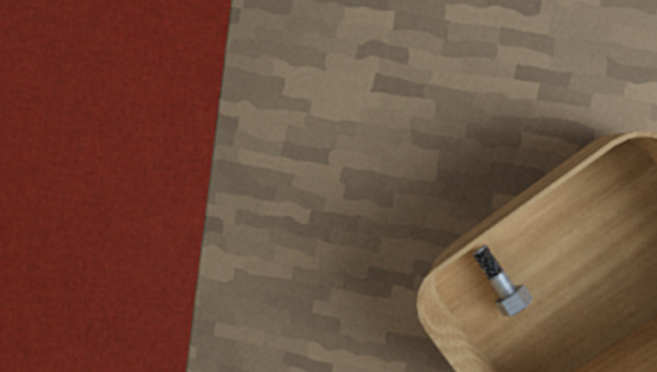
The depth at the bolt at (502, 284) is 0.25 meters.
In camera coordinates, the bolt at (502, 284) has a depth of 0.25 meters.
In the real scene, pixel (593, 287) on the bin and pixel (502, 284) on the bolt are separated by 0.044 meters, point to point.
